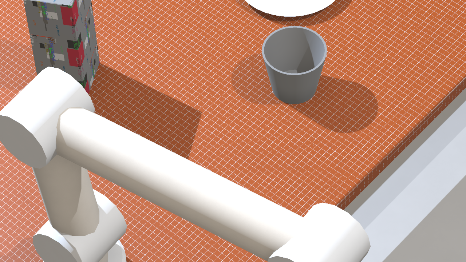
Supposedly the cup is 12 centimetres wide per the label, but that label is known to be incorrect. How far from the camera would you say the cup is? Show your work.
Actual span ~ 8.4 cm
Opposite edges: (267, 72), (325, 55)
Span in pixels = sqrt((325 - 267)**2 + (72 - 55)**2) = 60 px
Focal length ~ 1720 px
Depth = focal length * actual span / span in pixels = 1720 * 8.4 / 60 = 240.8 cm
